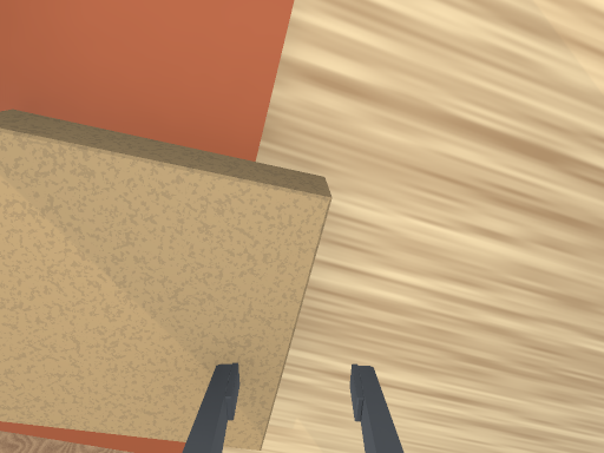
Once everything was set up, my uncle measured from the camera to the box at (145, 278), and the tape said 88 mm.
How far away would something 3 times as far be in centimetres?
26.4
